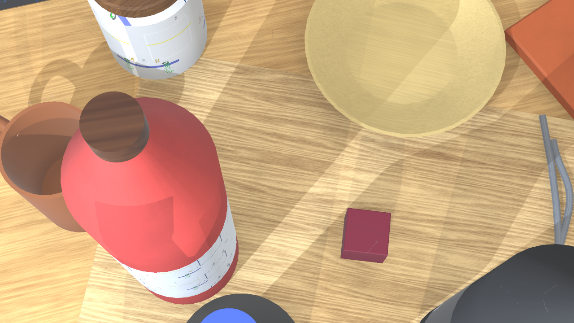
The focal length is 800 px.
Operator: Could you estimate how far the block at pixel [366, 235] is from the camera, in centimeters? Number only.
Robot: 63.5
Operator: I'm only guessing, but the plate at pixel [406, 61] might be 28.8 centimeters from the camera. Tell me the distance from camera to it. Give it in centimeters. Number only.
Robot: 71.5
